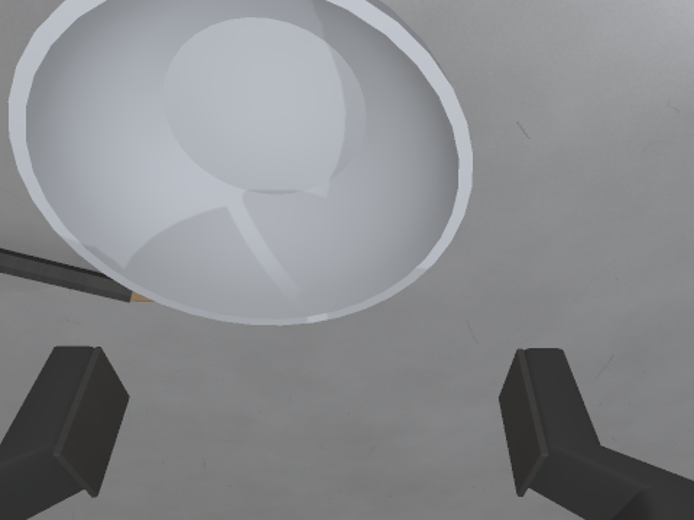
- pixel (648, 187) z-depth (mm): 166
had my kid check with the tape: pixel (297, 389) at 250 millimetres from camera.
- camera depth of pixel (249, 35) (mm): 128
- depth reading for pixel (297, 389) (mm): 250
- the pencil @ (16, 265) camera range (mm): 181
